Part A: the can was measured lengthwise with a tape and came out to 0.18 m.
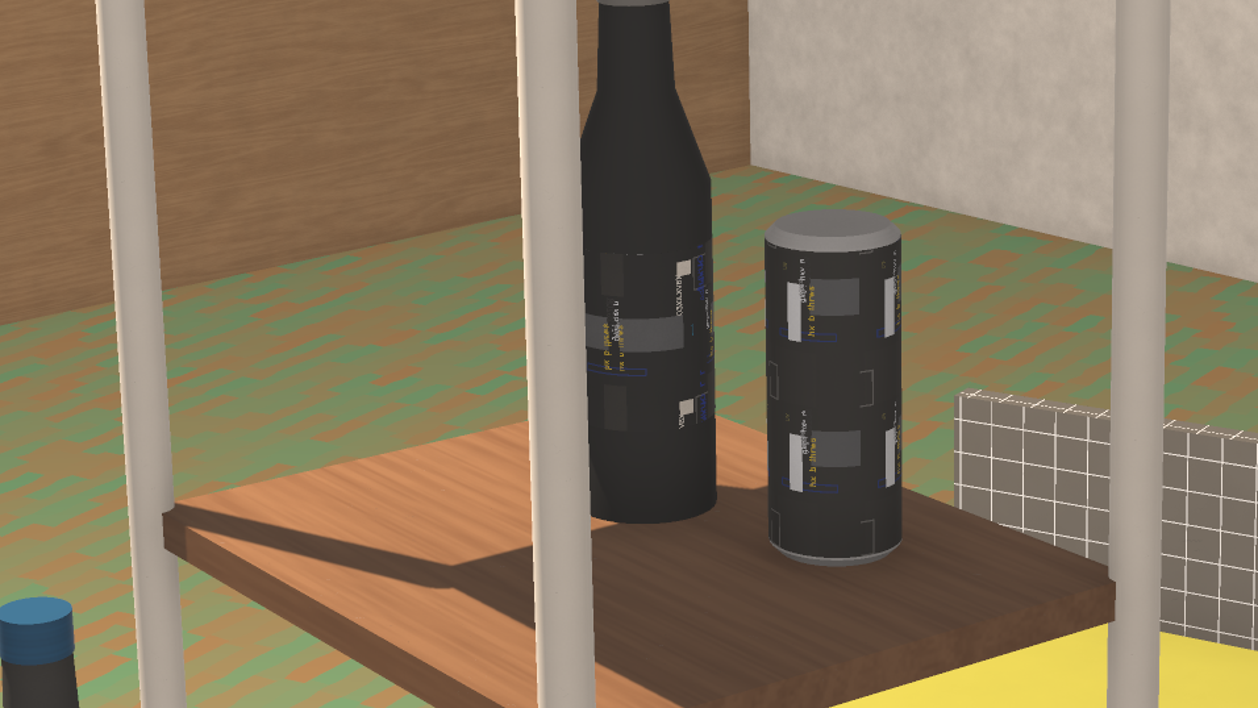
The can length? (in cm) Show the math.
Real size: about 18.0 cm (from the question)
There's nothing to calculate: the length is 18.0 cm.
